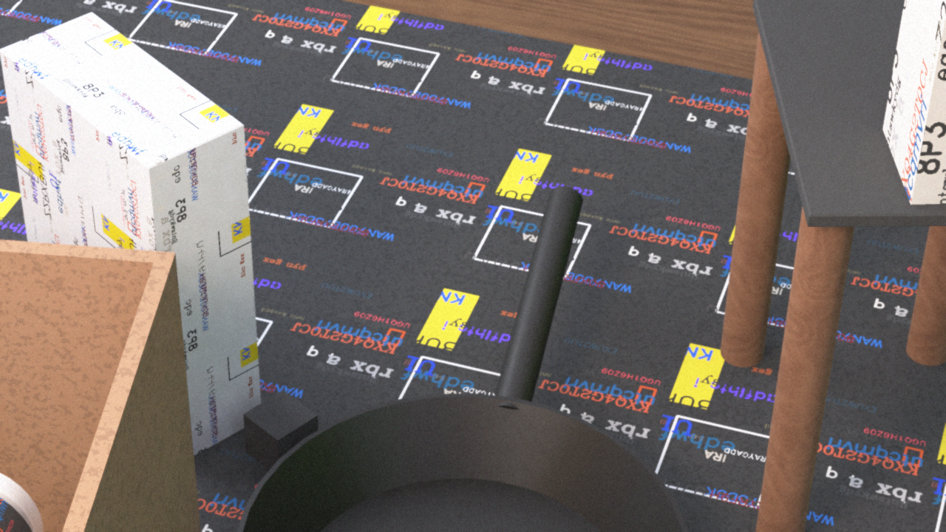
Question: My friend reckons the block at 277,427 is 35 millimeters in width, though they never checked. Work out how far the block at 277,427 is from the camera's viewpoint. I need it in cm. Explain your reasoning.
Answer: Physical span ≈ 4.3 cm
Edge pixels: (246, 450), (302, 404)
Span in the image = sqrt((302 - 246)^2 + (450 - 404)^2) = 72 px
Focal length ≈ 2130 px
Distance from the camera = focal length * physical span / span in the image = 2130 * 4.3 / 72 = 127.2 cm
